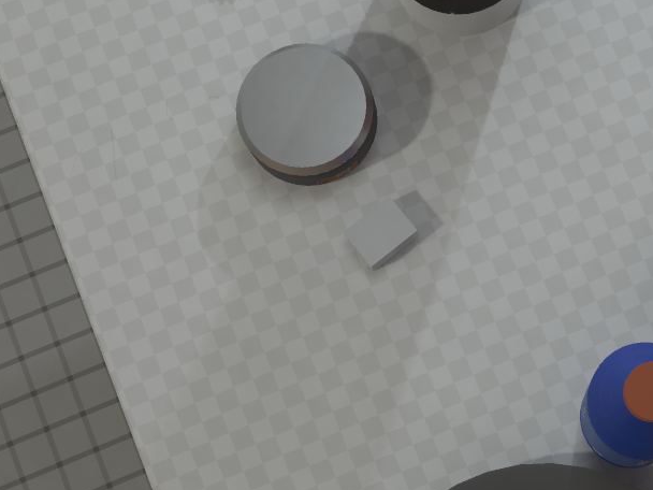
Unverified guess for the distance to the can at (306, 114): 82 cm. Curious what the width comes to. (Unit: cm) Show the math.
Depth ≈ 89.8 cm
Edge pixels: (250, 152), (364, 76)
Apparent size = √((364 − 250)² + (152 − 76)²) = 137 px
Focal length ≈ 1460 px
Real size = depth × apparent size ÷ focal length = 89.8 × 137 ÷ 1460 = 8.4 cm
